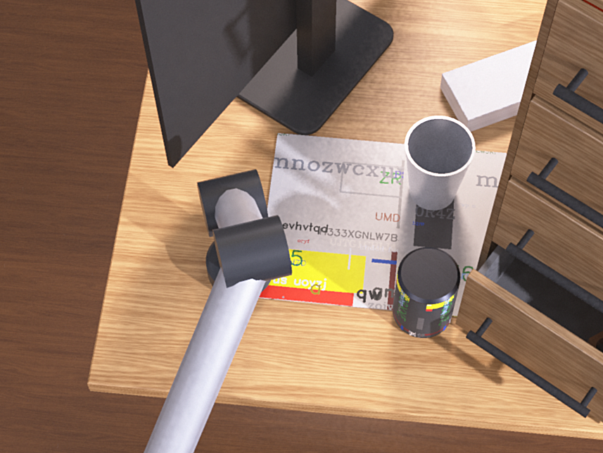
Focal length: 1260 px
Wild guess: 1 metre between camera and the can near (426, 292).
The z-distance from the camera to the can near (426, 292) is 1.46 metres.
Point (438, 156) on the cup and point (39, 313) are 1.23 metres apart.
